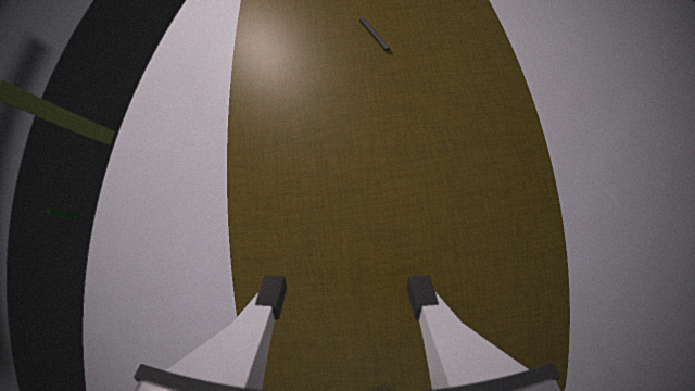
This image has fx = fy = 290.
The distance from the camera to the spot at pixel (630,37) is 14.7 centimeters.
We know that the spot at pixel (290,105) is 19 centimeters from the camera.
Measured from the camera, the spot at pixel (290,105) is 19 centimeters away.
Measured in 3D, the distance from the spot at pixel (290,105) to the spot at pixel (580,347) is 26 centimeters.
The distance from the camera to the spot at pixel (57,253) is 152.5 centimeters.
